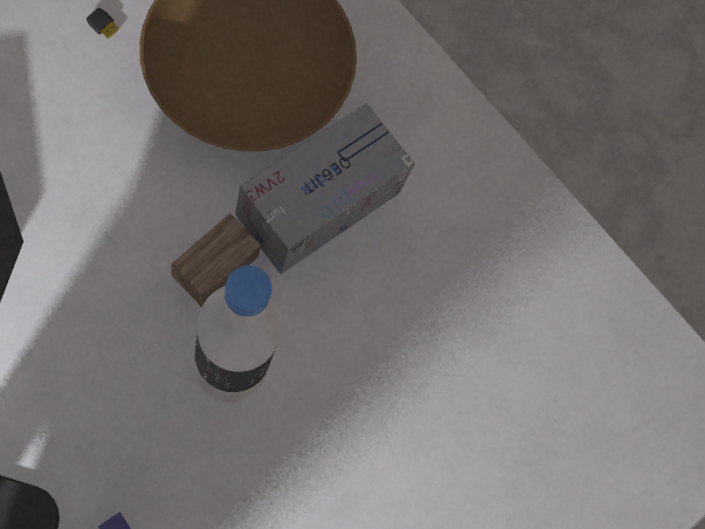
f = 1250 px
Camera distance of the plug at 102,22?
~42.8 in
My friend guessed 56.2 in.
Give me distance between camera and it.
~42.8 in
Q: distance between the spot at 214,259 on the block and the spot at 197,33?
~8.7 in
